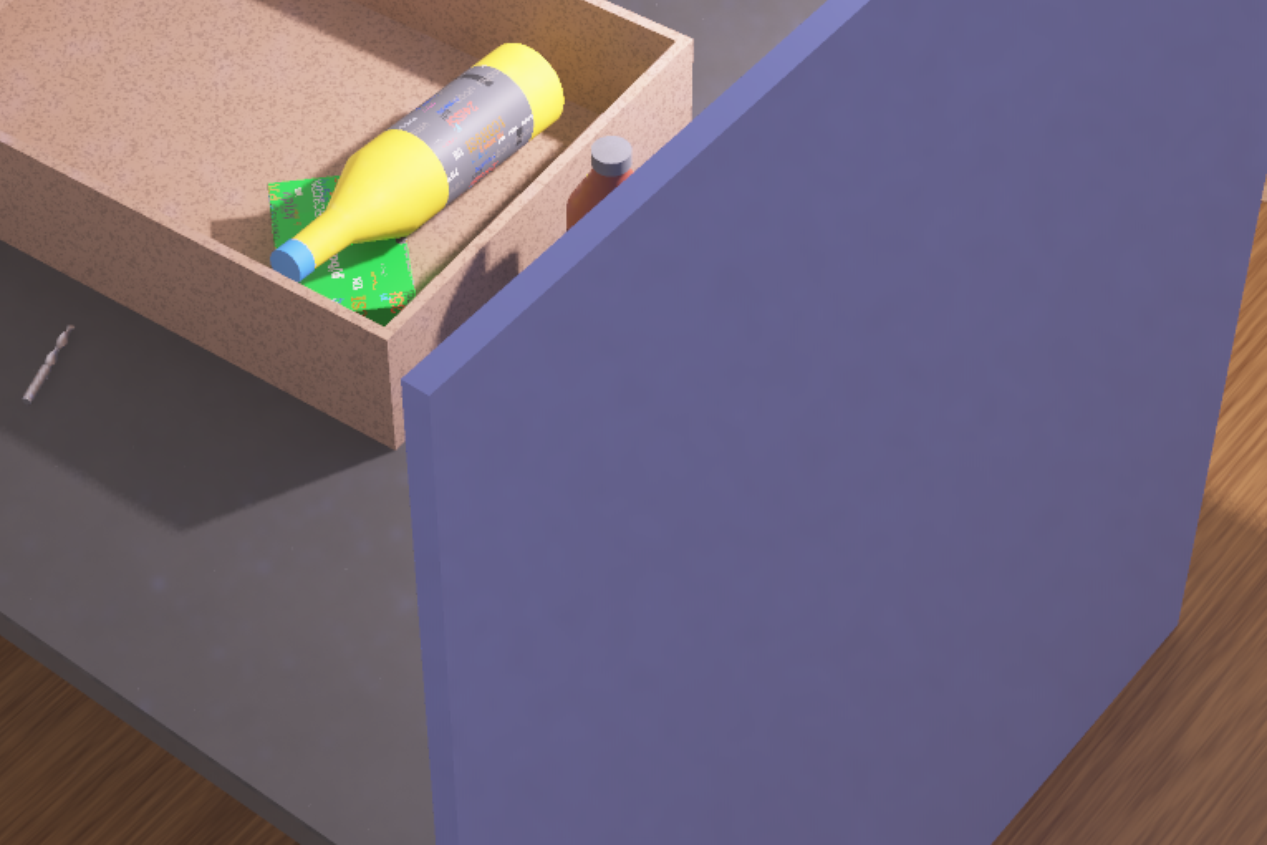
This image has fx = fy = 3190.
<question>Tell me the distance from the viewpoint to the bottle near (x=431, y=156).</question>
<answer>Somewhere near 2.46 m.</answer>
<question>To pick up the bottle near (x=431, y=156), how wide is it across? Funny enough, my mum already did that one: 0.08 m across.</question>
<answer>I'll go with the given 0.08 m.</answer>
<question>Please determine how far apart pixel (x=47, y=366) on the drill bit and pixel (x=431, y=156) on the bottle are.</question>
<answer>Straight line: 0.36 m.</answer>
